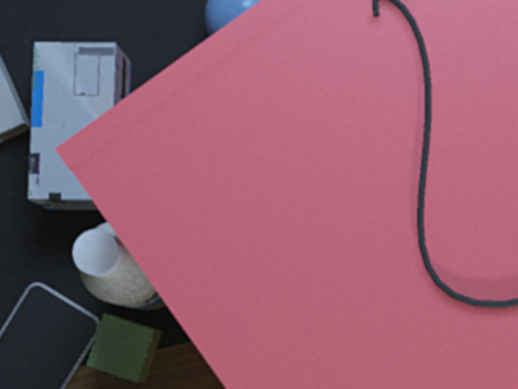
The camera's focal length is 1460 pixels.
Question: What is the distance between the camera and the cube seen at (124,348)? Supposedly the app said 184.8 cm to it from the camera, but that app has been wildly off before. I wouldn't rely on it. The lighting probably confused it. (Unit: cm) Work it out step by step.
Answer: Physical size ≈ 4.9 cm
Opposite edges: (95, 338), (153, 358)
Size in pixels = √((153 − 95)² + (358 − 338)²) = 61 px
Depth = focal length × physical size / size in pixels = 1460 × 4.9 / 61 = 117.3 cm
